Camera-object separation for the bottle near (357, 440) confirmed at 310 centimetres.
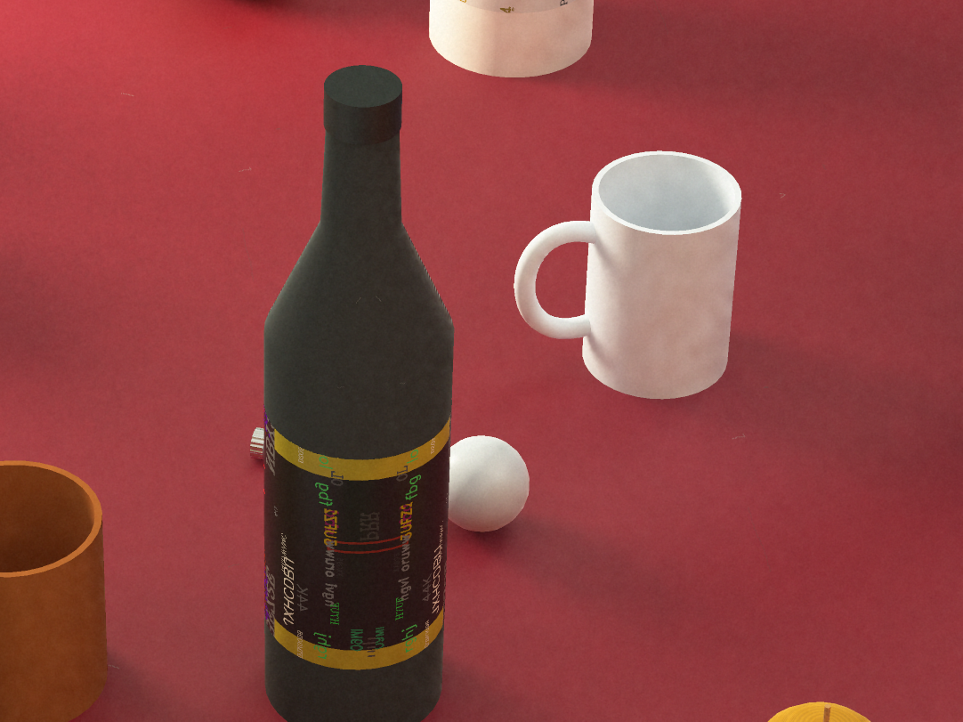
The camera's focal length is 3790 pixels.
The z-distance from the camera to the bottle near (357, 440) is 310 centimetres.
